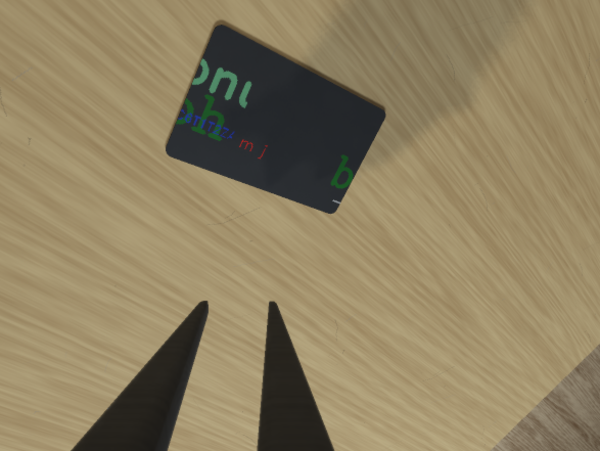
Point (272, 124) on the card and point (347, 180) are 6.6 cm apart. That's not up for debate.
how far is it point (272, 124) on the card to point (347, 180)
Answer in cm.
6.6
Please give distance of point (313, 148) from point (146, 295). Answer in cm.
13.7
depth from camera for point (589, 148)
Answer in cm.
38.8
